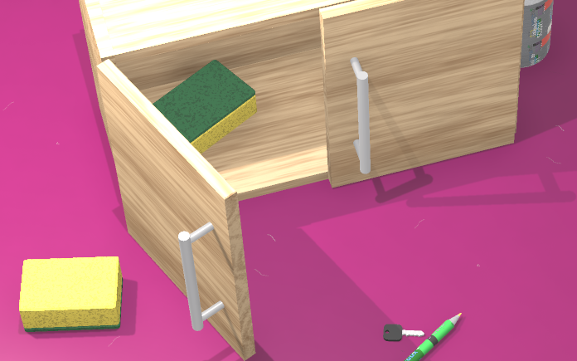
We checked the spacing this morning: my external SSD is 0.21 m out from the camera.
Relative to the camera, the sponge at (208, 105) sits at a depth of 2.09 m.
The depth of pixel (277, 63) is 2.17 m.
